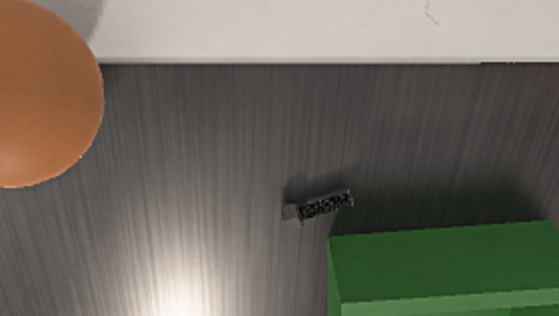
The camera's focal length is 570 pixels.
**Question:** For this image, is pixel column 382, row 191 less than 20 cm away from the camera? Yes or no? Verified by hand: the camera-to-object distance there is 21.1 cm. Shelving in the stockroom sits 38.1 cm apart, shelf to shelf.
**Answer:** No.

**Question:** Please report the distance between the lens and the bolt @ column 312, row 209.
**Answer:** 20.6 cm.

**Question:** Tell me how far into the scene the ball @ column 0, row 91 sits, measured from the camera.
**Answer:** The camera is 12.9 cm from the ball @ column 0, row 91.

